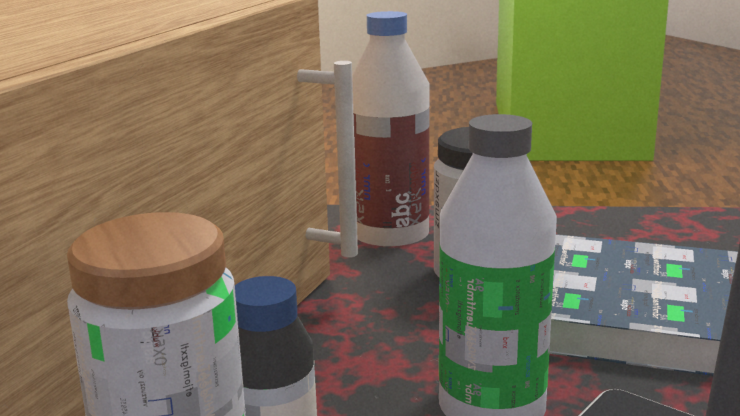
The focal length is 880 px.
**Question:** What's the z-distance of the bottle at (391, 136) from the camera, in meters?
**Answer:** 0.648 m

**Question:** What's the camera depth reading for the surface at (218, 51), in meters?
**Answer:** 0.462 m

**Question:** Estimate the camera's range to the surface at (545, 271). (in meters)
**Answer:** 0.434 m

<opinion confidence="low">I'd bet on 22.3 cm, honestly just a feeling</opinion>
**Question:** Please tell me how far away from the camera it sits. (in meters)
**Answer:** 0.434 m

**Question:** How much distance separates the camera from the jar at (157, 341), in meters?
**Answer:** 0.297 m

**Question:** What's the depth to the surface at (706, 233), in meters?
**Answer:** 0.69 m

